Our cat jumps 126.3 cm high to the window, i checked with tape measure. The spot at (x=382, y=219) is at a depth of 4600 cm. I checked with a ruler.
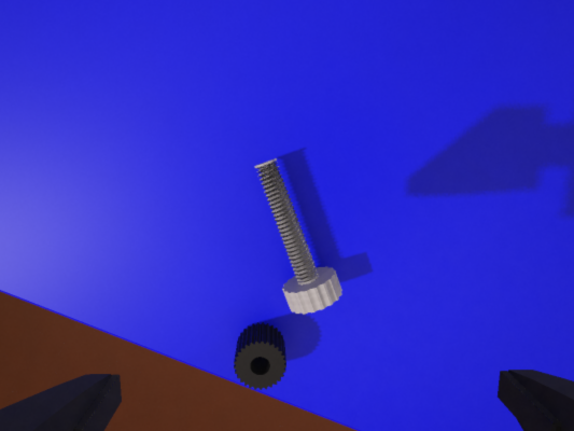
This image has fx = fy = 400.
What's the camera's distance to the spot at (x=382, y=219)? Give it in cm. I think there's been a mix-up: it looks like 17.9 cm, not 4600 cm.
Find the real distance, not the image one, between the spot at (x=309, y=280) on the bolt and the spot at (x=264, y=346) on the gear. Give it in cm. 3.4 cm
